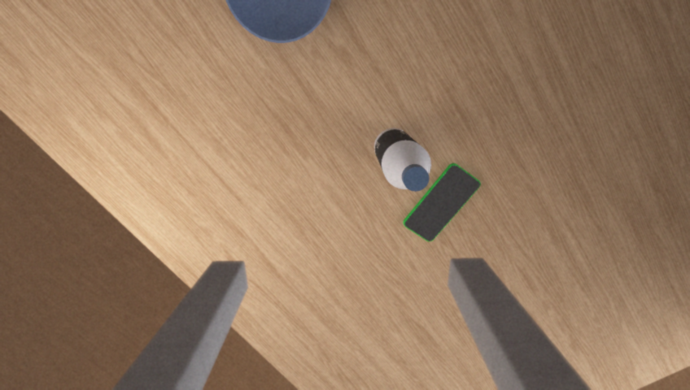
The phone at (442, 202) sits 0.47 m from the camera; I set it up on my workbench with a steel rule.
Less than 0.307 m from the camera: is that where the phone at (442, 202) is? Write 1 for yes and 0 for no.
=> 0
